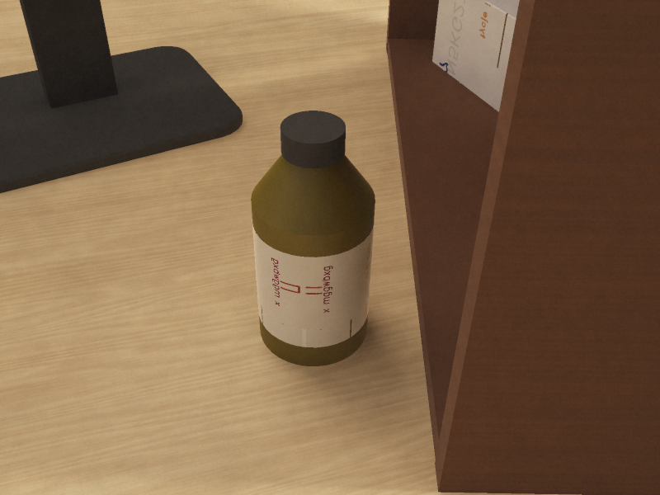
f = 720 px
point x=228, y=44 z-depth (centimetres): 70.4
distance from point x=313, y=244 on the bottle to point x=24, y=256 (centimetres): 22.2
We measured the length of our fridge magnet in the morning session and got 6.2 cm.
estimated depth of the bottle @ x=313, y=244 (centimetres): 33.2
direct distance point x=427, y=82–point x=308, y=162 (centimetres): 32.4
